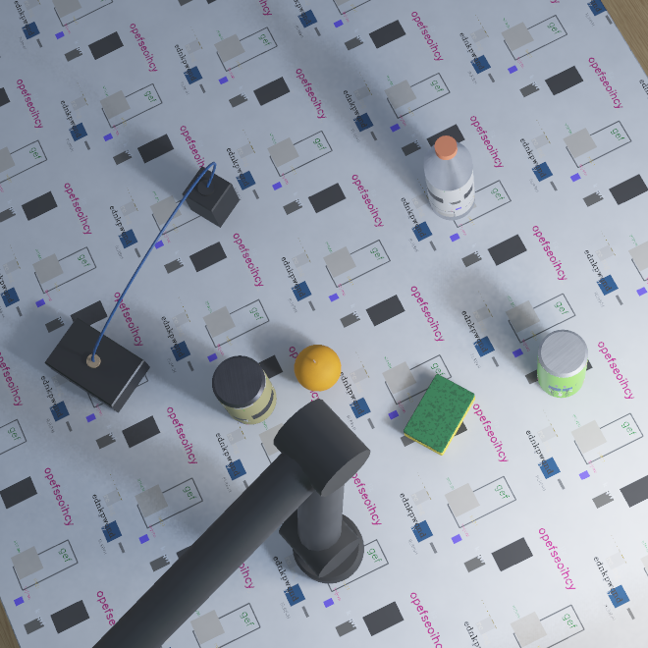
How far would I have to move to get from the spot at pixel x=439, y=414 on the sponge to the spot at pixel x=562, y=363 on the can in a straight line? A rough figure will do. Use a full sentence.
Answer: The straight-line distance between the spot at pixel x=439, y=414 on the sponge and the spot at pixel x=562, y=363 on the can is 0.2 m.
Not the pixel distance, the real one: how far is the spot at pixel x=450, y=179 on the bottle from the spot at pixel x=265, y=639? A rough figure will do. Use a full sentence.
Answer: As the crow flies, the spot at pixel x=450, y=179 on the bottle to the spot at pixel x=265, y=639 is 0.7 m.
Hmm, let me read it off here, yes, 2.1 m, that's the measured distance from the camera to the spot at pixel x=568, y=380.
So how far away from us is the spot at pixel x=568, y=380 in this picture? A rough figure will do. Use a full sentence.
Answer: The camera sees the spot at pixel x=568, y=380 at a depth of 2.1 m.
